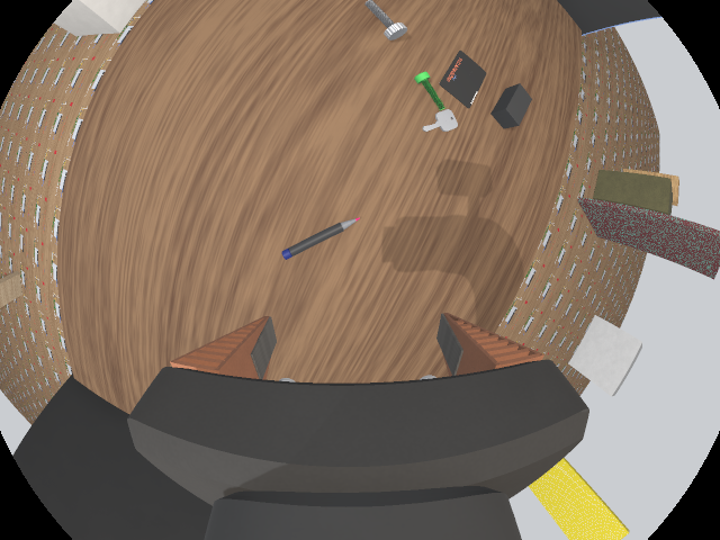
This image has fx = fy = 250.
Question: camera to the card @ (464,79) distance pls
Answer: 24.4 centimetres

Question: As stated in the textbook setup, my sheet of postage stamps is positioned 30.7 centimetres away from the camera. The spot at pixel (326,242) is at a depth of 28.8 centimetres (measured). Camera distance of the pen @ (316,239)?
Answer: 27.3 centimetres

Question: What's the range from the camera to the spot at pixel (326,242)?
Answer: 28.8 centimetres

